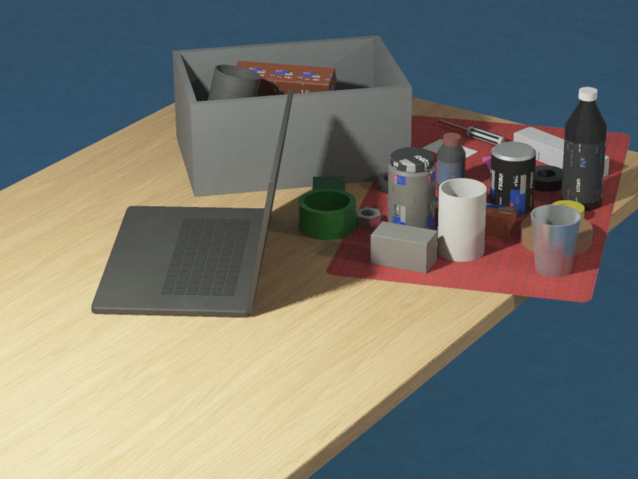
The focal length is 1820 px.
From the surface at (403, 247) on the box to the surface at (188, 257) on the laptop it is 0.34 meters.
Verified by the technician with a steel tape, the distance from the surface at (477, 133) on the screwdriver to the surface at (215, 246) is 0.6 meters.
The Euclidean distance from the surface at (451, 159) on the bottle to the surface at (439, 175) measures 0.04 meters.
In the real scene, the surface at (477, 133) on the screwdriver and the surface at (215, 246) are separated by 0.6 meters, point to point.
